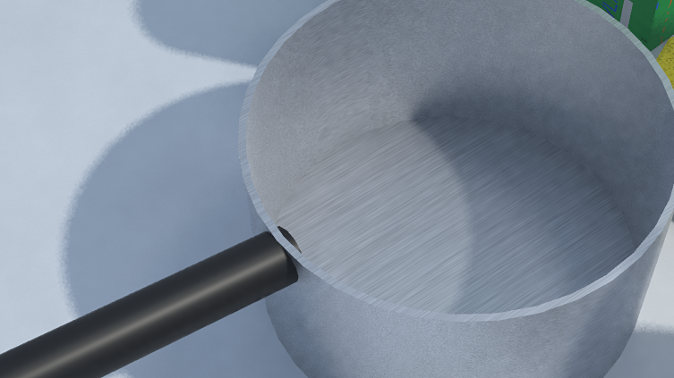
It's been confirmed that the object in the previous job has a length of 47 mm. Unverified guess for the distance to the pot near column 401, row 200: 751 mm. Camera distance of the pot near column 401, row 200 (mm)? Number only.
645
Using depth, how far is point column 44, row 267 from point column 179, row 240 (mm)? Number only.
60
